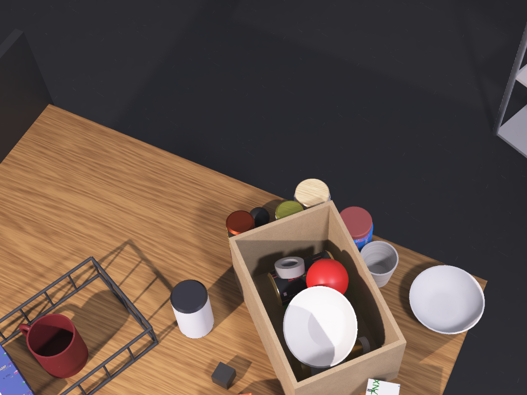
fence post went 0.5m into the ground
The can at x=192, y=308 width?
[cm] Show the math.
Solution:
Depth ≈ 144.9 cm
Edges: (175, 314), (210, 303)
Span in the image = sqrt((210 - 175)^2 + (314 - 303)^2) = 37 px
Focal length ≈ 830 px
Actual span = depth * span in the image / focal length = 144.9 * 37 / 830 = 6.5 cm
